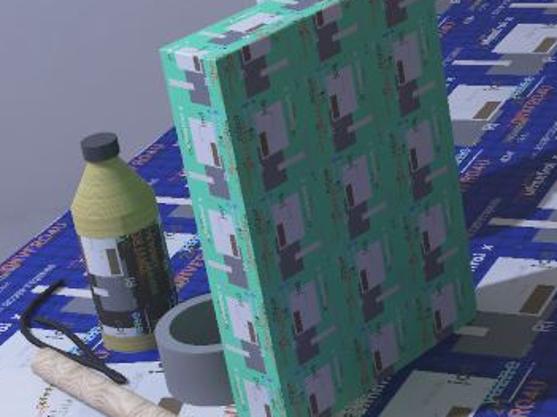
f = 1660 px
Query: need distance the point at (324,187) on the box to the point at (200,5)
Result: 270.8 centimeters
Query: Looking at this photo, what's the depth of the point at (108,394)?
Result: 127.5 centimeters
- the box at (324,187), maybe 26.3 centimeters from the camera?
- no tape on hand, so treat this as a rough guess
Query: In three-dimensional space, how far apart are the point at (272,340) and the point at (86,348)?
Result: 26.4 centimeters
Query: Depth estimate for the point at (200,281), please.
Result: 147.9 centimeters
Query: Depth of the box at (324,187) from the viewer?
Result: 118 centimeters
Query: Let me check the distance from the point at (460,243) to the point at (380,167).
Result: 12.2 centimeters
